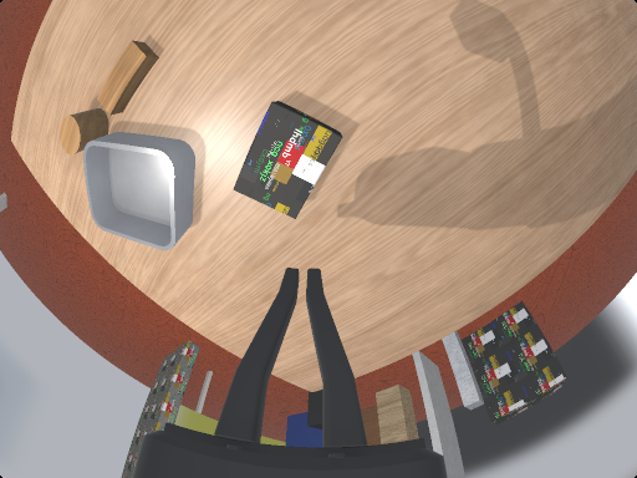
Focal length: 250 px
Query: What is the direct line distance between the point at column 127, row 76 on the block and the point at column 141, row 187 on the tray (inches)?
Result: 4.4 in
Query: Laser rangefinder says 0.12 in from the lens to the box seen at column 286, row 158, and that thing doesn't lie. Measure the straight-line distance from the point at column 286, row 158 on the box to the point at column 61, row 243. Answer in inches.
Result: 101.3 in
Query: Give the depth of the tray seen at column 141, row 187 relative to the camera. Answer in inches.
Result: 8 in
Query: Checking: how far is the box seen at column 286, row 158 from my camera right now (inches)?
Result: It looks closer to 6.5 in, so I'd double-check that 0.12 in.
